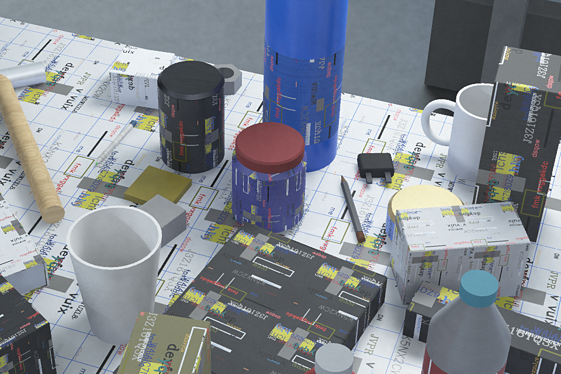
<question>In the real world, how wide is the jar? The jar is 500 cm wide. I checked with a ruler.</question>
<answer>About 7.7 cm, going by the photo. Is 500 cm a typo?</answer>
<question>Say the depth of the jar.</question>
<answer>119.8 cm</answer>
